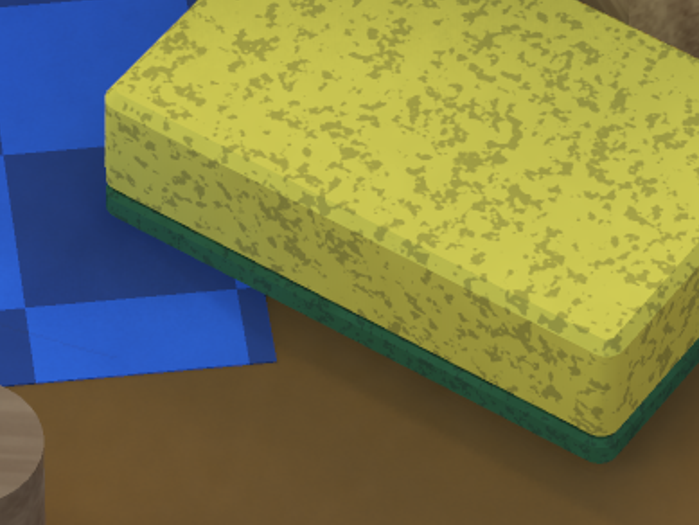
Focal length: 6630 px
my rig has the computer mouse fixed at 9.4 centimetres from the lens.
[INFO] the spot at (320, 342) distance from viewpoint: 113.4 centimetres.
